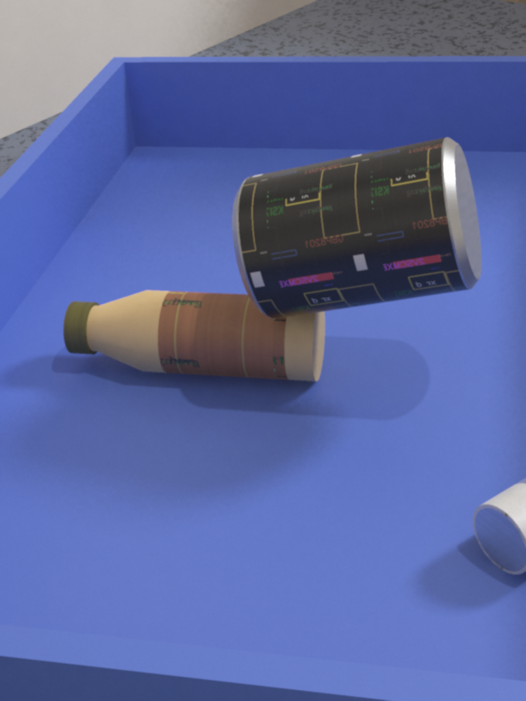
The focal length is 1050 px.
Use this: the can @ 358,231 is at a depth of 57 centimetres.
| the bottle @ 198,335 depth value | 65.8 centimetres. |
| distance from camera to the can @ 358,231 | 57 centimetres. |
